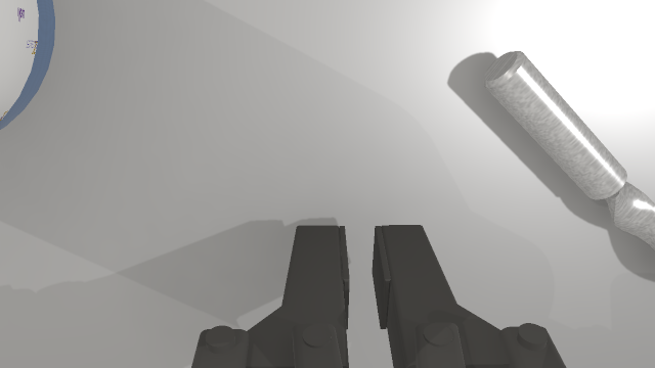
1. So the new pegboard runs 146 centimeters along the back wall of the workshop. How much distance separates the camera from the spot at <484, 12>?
12.9 centimeters
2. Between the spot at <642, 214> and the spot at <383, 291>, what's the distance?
8.4 centimeters
